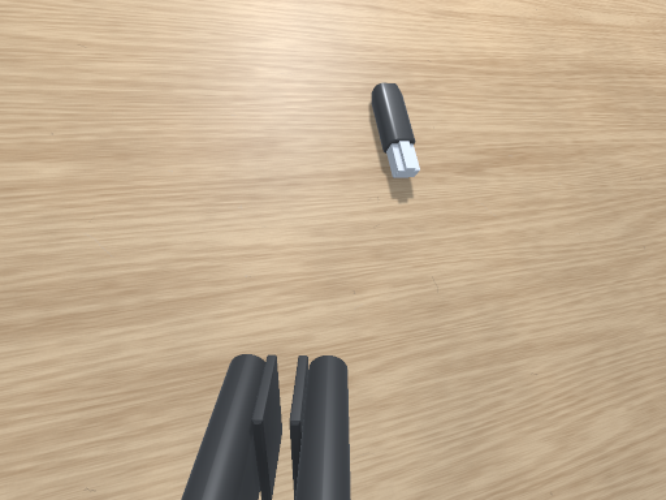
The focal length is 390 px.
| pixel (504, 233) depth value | 7.7 in. |
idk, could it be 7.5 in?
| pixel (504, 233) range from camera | 7.7 in. |
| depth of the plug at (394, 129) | 7.3 in. |
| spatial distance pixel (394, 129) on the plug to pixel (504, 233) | 3 in. |
